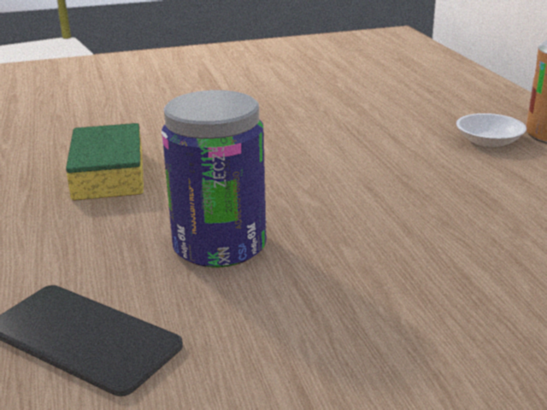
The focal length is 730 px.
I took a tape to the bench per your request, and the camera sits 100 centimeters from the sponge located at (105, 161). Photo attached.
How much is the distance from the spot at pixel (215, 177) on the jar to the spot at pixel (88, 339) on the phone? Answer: 21.3 centimeters
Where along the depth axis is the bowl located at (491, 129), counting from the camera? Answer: Depth: 119.5 centimeters.
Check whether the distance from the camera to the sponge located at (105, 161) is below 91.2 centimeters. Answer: no
